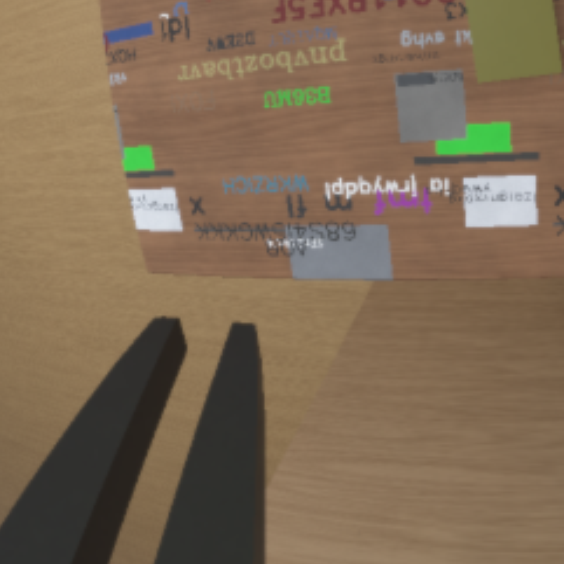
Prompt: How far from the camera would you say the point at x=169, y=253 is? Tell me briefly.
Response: Estimated at 425 mm.

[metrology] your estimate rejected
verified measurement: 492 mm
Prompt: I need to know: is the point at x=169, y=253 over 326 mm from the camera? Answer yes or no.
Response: Yes.

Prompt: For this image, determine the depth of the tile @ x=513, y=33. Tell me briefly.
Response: 301 mm from the camera.

